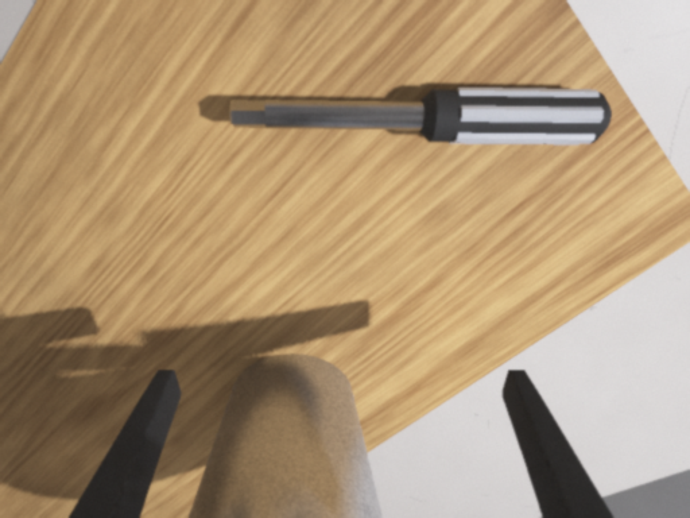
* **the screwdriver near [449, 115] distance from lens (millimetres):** 133
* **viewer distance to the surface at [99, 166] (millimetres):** 151
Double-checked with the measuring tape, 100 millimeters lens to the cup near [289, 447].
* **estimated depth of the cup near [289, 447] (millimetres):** 100
